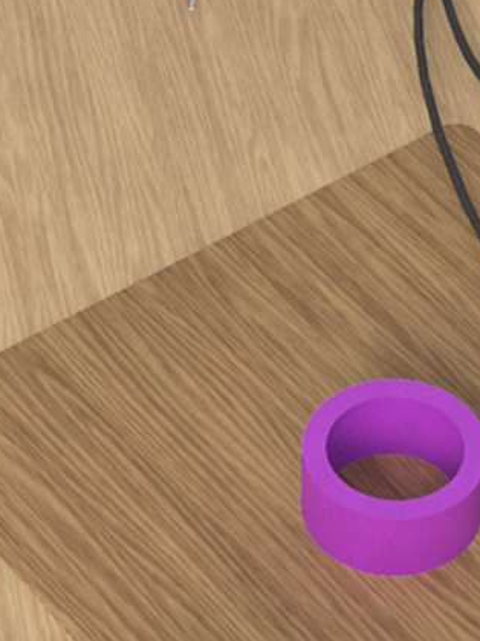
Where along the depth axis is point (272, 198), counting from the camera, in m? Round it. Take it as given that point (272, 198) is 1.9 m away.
1.9
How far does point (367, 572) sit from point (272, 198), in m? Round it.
0.3
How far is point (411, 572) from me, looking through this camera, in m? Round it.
1.7
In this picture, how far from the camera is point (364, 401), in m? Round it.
1.7
